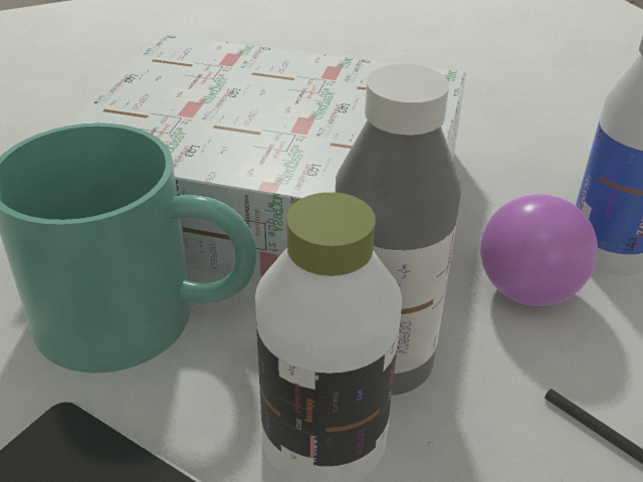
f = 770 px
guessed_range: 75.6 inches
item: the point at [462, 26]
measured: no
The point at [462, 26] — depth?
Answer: About 26.5 inches from the camera.
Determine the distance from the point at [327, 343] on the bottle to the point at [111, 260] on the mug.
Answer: Around 4.4 inches.
